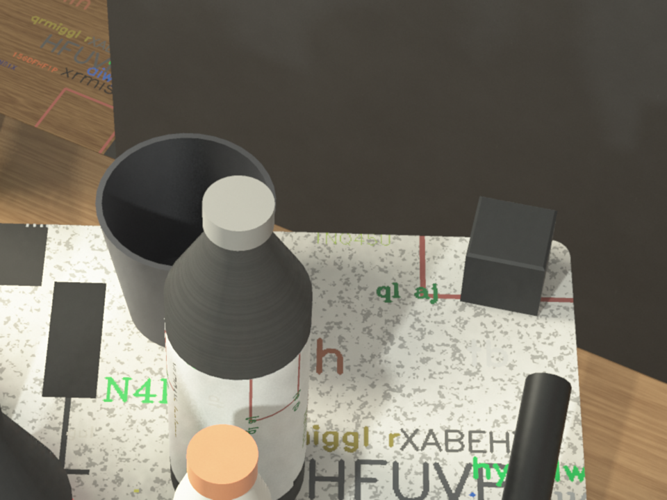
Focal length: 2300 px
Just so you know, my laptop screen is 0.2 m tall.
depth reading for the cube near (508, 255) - 1.15 m
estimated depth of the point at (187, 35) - 1.68 m
